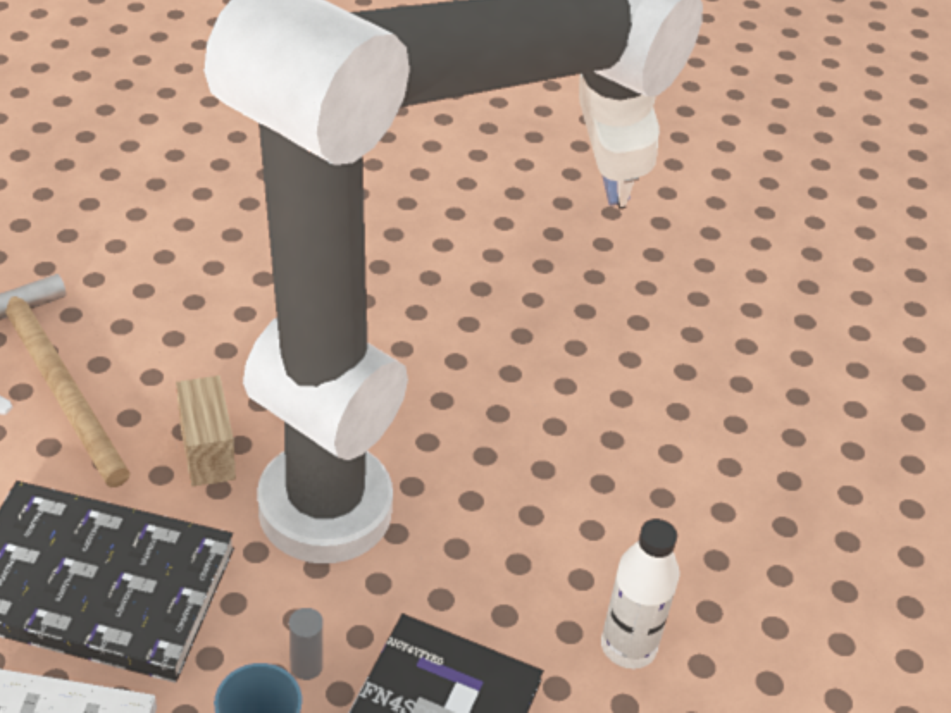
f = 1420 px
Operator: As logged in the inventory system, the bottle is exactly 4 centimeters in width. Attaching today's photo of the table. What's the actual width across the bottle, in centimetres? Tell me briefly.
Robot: 4 centimeters
